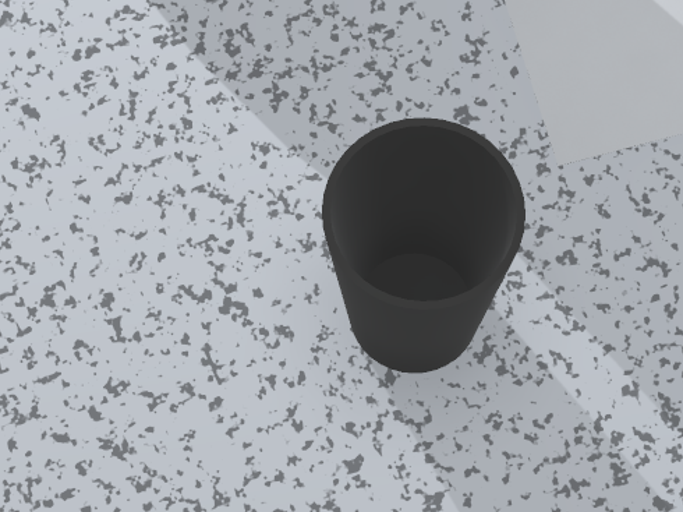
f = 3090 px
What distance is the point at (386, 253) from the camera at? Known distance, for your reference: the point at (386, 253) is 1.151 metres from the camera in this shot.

1.151 metres

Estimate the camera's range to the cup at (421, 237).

about 1.144 metres

